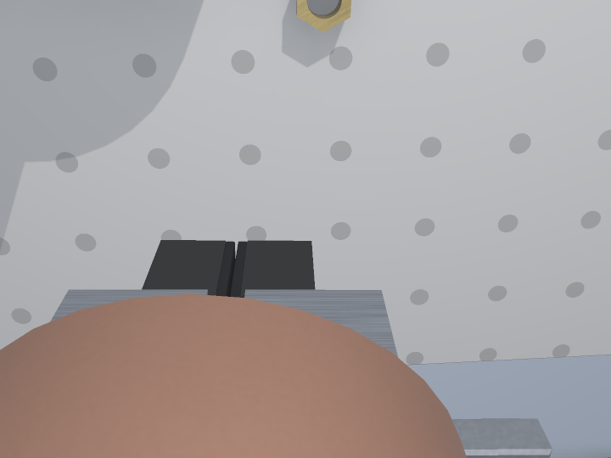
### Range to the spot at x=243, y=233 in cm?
around 21.4 centimetres

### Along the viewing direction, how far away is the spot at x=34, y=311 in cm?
around 22.6 centimetres

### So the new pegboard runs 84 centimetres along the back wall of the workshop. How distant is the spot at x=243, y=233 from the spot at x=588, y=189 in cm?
around 12.8 centimetres

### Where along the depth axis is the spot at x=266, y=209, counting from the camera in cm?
around 21 centimetres

